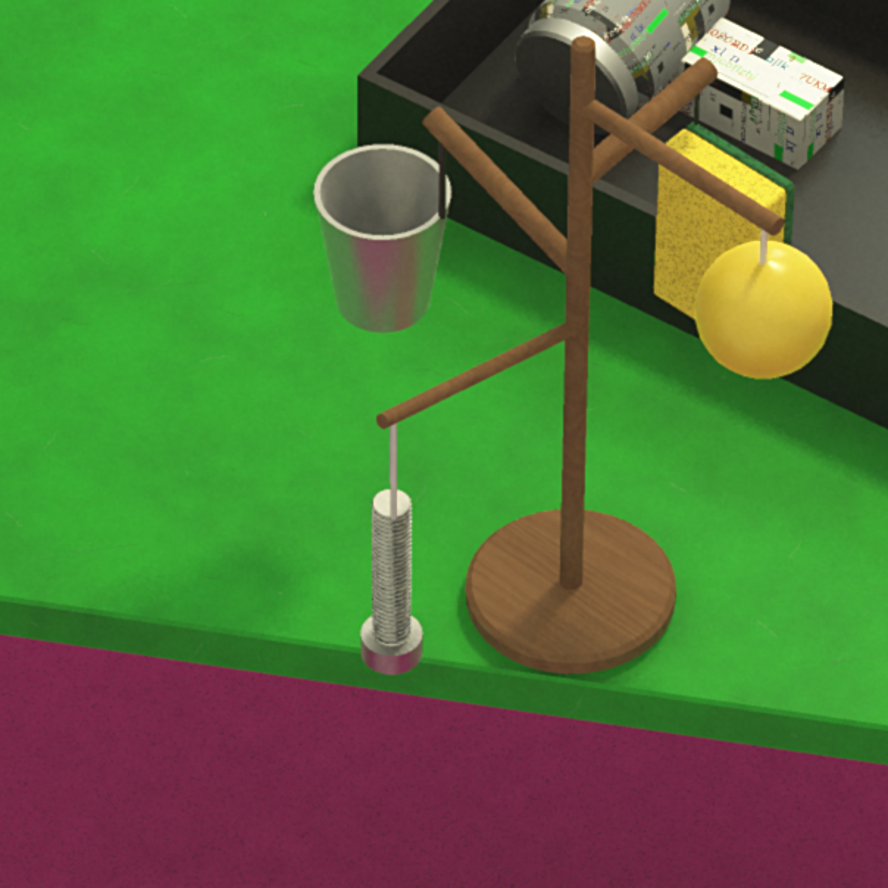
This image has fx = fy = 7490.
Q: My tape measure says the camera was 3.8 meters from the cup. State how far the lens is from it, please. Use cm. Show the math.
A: Distance ≈ 380.0 cm (given)
There's nothing to calculate: the depth is 380.0 cm.
